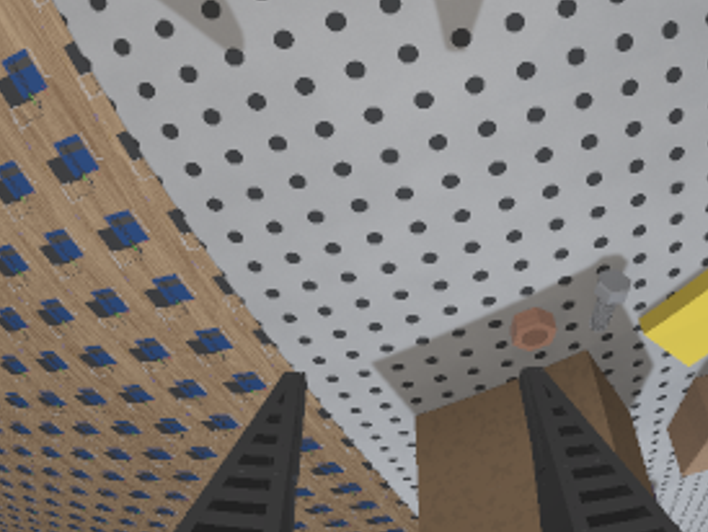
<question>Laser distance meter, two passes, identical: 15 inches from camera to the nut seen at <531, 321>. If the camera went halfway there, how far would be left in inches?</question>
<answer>7.5 inches</answer>
